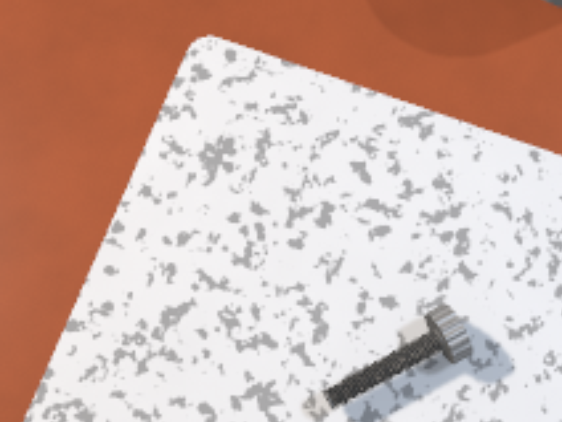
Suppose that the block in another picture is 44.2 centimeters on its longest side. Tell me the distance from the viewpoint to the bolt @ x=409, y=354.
about 37.8 centimeters
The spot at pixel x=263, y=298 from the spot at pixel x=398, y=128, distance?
about 9.8 centimeters
